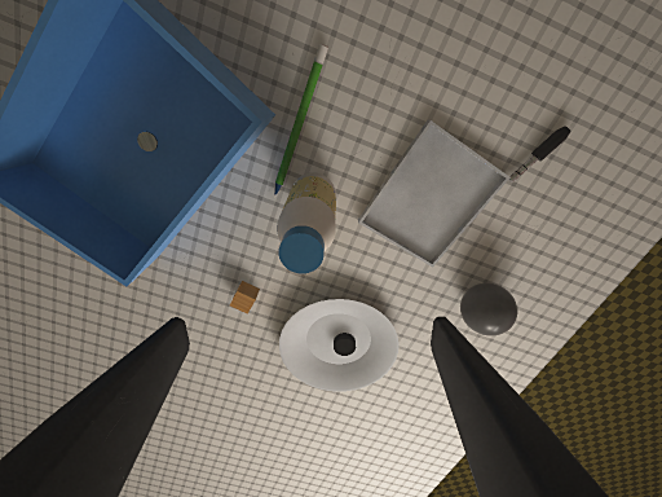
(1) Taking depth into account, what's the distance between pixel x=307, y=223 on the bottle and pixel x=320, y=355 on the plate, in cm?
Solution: 25.1
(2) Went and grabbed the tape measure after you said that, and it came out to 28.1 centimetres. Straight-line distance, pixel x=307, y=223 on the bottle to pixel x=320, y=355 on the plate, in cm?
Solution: 28.1
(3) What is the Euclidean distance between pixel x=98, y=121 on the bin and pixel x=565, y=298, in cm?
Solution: 58.9
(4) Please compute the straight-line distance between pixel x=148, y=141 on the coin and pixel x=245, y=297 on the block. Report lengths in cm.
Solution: 20.3
